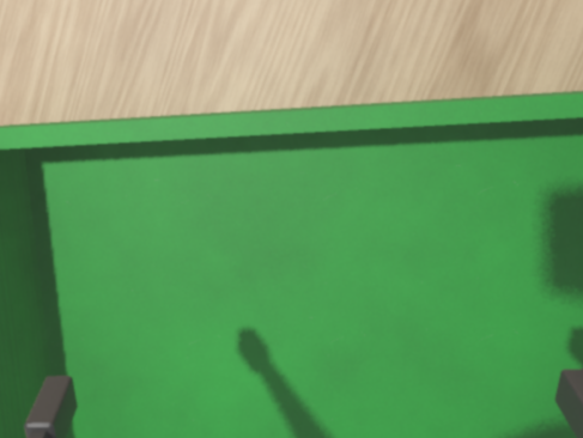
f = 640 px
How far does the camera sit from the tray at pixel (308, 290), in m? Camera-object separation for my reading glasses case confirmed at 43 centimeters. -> 0.237
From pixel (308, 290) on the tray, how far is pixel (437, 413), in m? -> 0.067
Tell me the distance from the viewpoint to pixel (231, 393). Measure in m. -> 0.247
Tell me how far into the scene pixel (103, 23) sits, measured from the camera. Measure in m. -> 0.226
